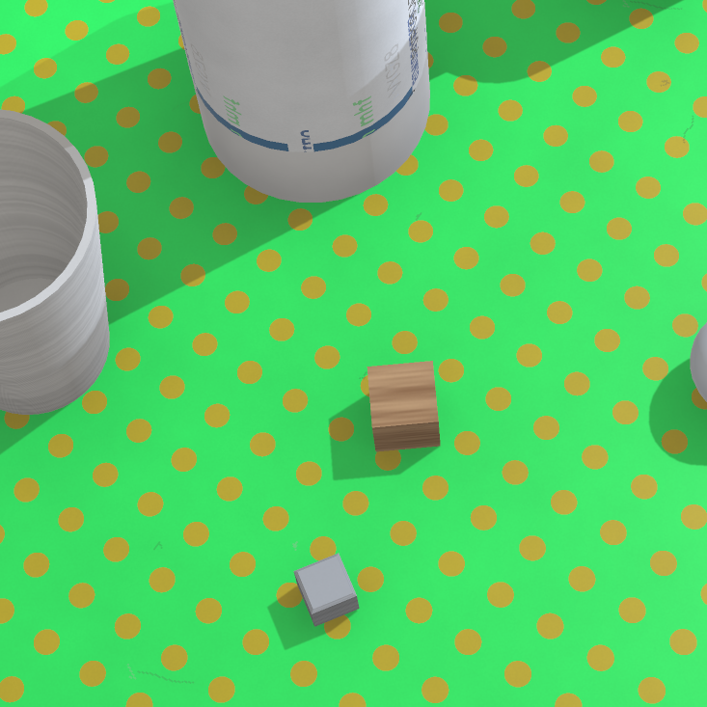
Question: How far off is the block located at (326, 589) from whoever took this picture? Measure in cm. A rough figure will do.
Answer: 81 cm

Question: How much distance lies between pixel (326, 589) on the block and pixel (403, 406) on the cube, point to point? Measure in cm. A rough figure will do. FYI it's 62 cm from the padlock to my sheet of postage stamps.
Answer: 7 cm

